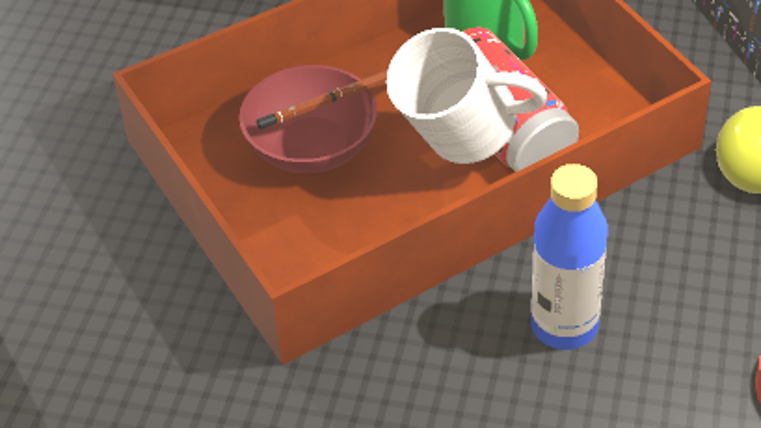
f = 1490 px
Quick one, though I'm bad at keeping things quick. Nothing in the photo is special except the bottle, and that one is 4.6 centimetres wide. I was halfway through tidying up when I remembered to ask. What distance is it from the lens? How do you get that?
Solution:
Real size ≈ 4.6 cm (given)
Edge pixels: (535, 255), (604, 258)
Size in pixels = √((604 − 535)² + (258 − 255)²) = 69 px
Depth = focal length × real size ÷ size in pixels = 1490 × 4.6 ÷ 69 = 99.3 cm
